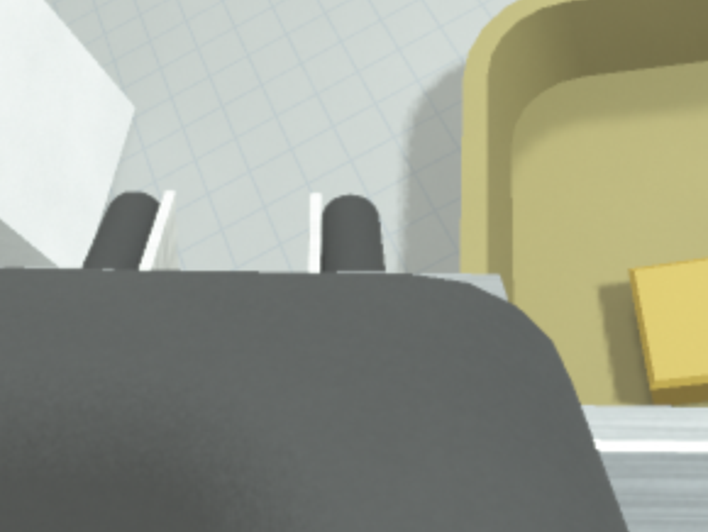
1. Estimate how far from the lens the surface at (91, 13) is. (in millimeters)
357 mm
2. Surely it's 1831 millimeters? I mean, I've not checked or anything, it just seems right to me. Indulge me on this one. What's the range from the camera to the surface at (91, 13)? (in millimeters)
357 mm
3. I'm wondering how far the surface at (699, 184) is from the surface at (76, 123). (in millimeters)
173 mm
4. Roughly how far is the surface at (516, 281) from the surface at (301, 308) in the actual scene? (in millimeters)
191 mm
